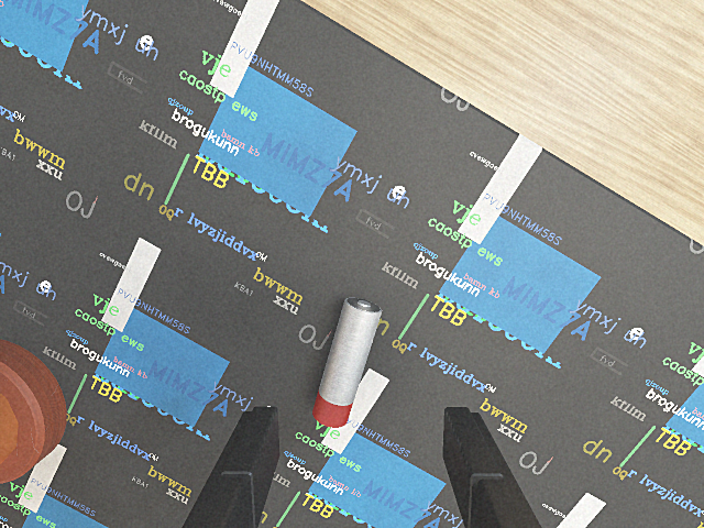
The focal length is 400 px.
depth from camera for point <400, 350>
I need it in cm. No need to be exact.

~23 cm.

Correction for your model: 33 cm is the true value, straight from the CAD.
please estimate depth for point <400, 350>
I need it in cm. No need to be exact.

33 cm.

